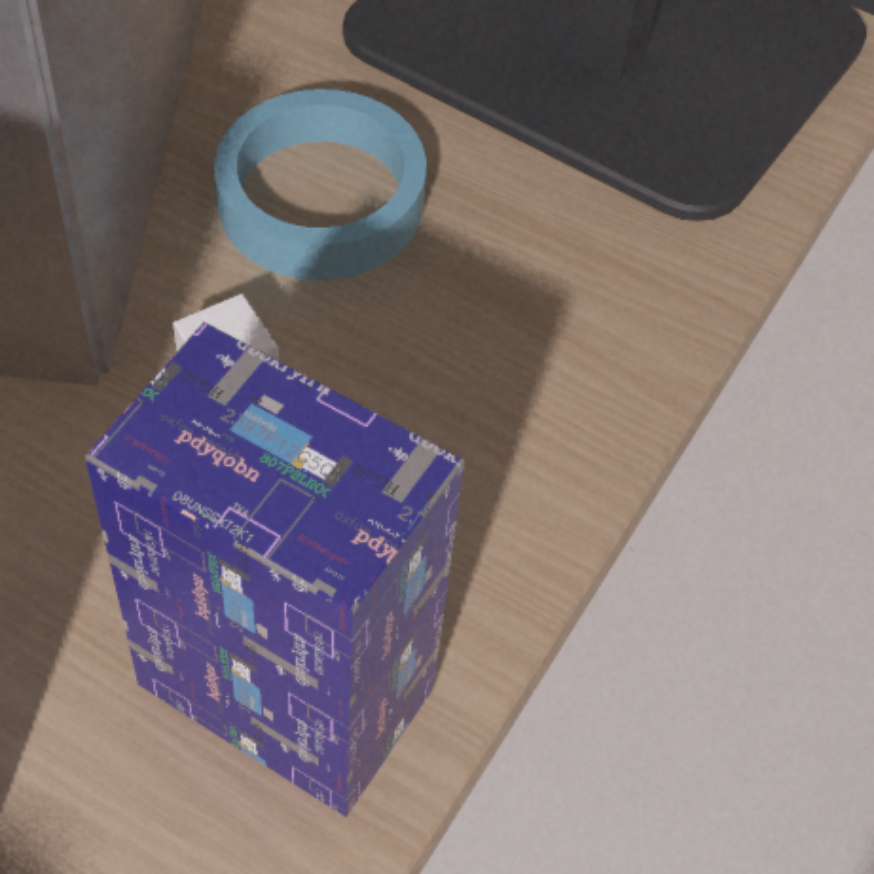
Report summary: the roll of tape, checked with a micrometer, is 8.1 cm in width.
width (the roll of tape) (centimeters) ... 8.1
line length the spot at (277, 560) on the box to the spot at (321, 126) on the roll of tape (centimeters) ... 31
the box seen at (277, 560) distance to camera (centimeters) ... 39
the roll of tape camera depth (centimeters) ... 65.3
